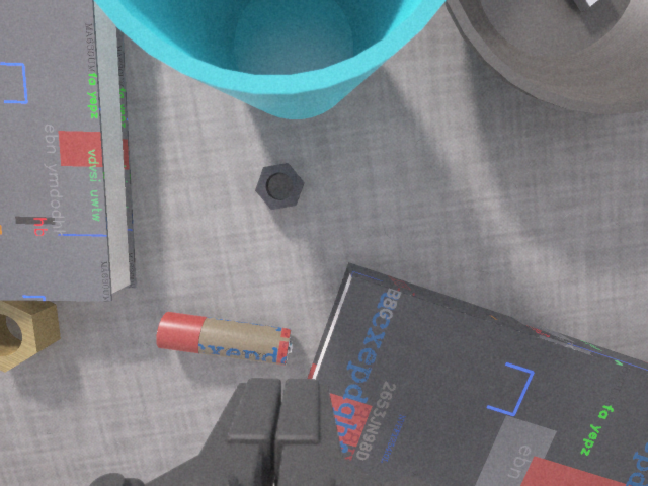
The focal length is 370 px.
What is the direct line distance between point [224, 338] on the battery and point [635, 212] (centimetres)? approx. 17.3 centimeters
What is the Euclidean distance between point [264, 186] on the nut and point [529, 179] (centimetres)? approx. 10.5 centimeters
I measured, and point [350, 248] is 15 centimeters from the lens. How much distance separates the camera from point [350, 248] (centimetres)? 15 centimeters
